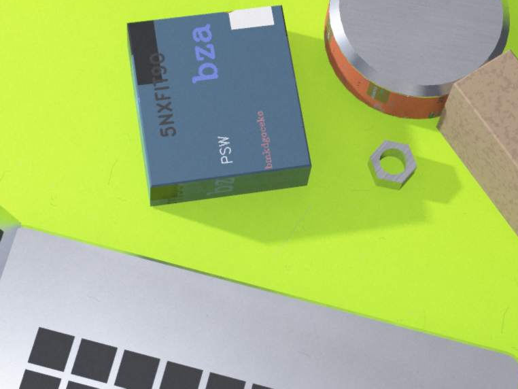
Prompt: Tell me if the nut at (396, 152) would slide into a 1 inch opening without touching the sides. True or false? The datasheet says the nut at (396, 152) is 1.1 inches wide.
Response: False.

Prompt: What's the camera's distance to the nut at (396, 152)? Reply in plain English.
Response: The depth is 44.1 inches.

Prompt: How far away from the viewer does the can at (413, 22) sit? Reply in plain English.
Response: 43.9 inches from the camera.

